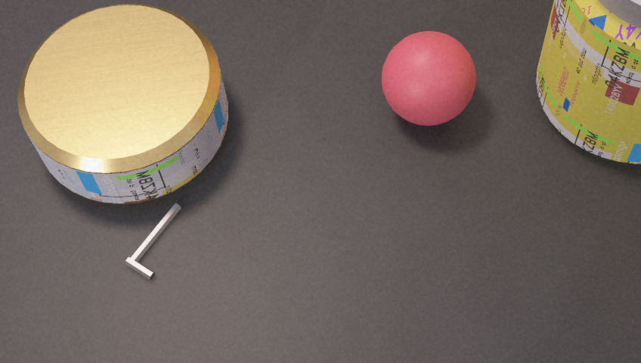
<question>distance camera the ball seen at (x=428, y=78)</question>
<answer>40.3 cm</answer>
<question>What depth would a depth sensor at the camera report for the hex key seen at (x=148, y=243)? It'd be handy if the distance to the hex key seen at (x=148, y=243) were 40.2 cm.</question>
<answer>41 cm</answer>
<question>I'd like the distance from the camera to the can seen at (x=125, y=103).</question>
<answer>40.6 cm</answer>
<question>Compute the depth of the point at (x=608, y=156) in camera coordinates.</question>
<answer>41.4 cm</answer>
